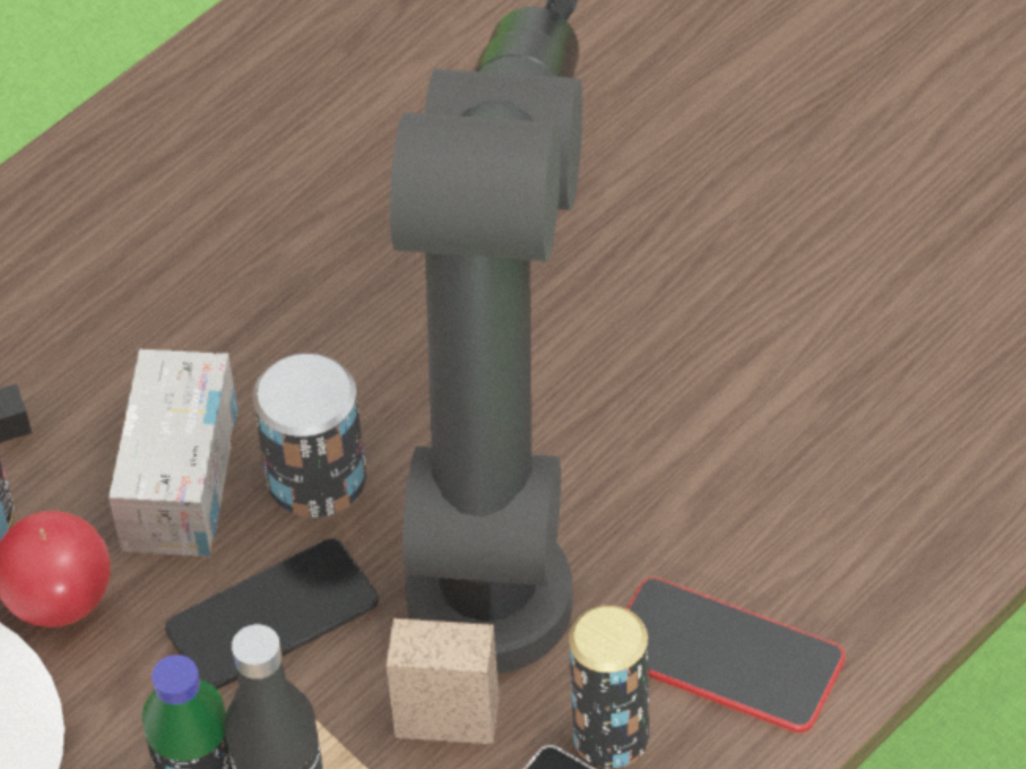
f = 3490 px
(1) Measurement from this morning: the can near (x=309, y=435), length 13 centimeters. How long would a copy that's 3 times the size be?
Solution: 39 centimeters
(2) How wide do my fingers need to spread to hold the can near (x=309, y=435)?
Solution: 8 centimeters
